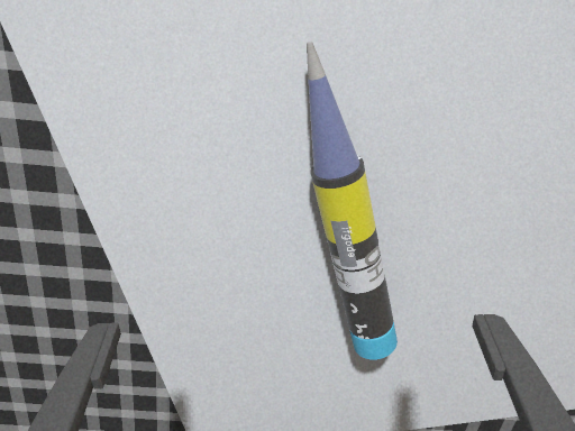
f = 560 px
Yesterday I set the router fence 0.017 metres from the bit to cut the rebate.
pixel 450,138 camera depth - 0.19 metres
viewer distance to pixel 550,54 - 0.18 metres
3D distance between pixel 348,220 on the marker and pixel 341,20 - 0.06 metres
